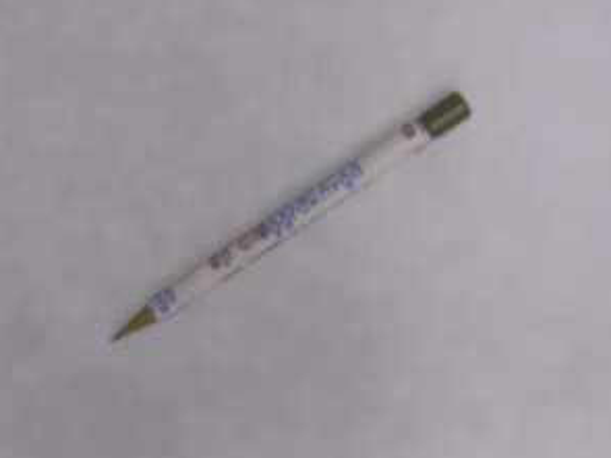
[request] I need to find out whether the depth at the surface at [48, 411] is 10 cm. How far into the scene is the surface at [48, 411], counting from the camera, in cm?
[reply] 22 centimetres
